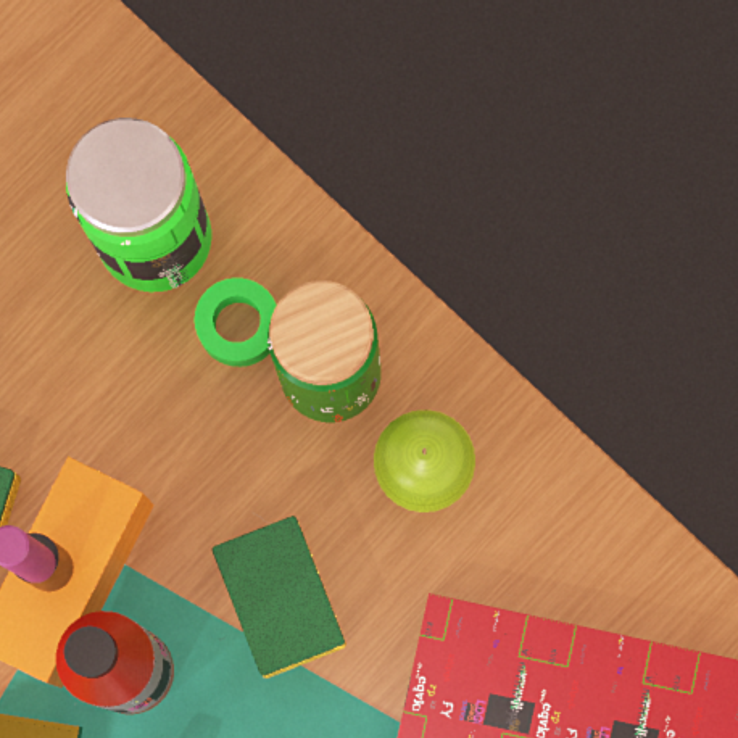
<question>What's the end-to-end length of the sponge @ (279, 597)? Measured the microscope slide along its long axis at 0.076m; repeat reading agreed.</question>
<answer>close to 0.09m</answer>
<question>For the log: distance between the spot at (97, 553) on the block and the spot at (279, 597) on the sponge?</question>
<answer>0.12m or so.</answer>
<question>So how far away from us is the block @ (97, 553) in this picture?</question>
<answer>1.32m, roughly.</answer>
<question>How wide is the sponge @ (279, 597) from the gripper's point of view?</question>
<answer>That'd be about 0.06m.</answer>
